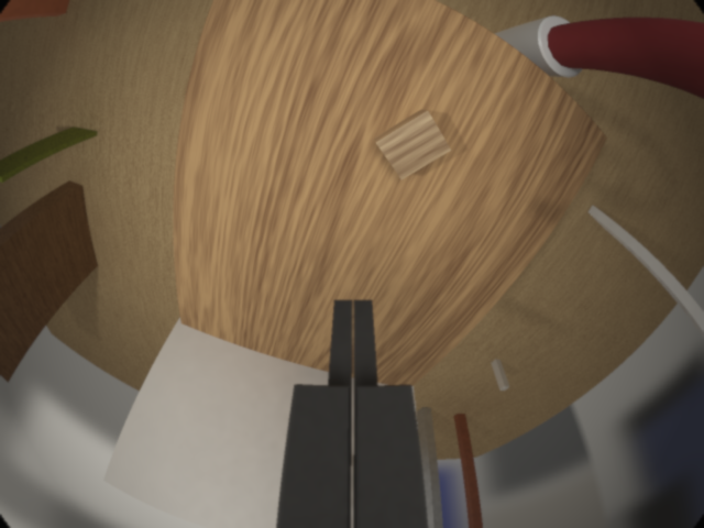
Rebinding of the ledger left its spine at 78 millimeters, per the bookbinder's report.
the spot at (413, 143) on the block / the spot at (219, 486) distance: 617 millimeters.
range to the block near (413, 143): 281 millimeters.
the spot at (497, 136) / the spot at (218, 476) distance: 706 millimeters.
